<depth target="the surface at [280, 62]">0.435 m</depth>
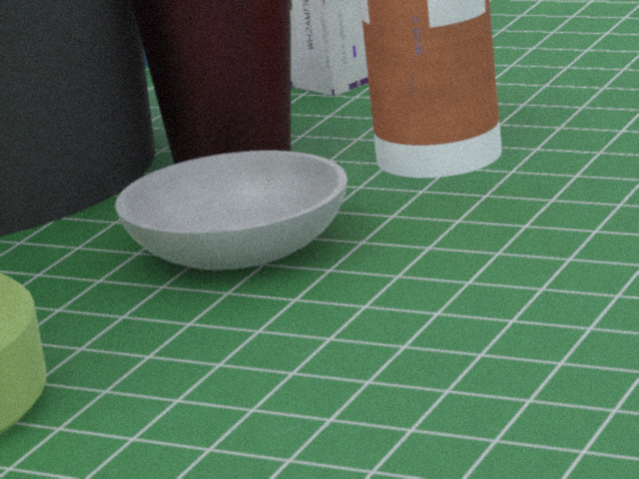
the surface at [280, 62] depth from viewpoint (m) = 0.435
